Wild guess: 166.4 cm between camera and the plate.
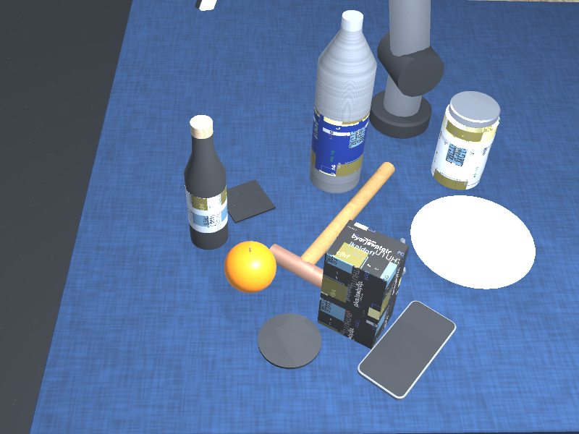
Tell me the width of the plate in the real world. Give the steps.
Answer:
Depth ≈ 108.4 cm
Edge pixels: (412, 222), (533, 262)
Size in the image = √((533 − 412)² + (262 − 222)²) = 127 px
Focal length ≈ 700 px
Real size = depth × size in the image / focal length = 108.4 × 127 / 700 = 19.7 cm
